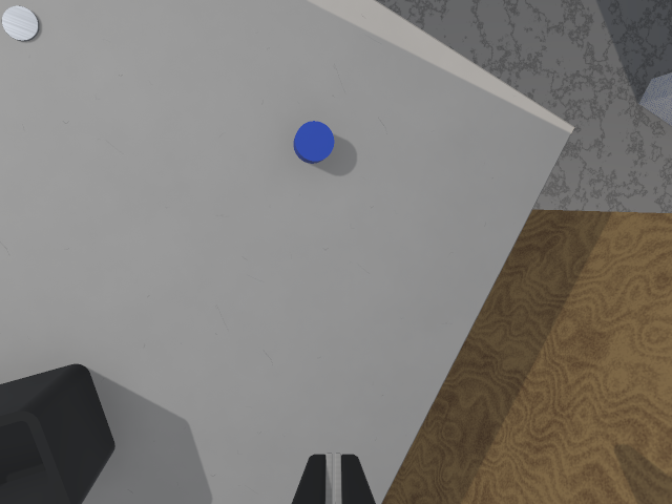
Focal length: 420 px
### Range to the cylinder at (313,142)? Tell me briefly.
Close to 32.4 cm.

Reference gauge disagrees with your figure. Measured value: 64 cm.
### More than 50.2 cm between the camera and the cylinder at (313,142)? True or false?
True.

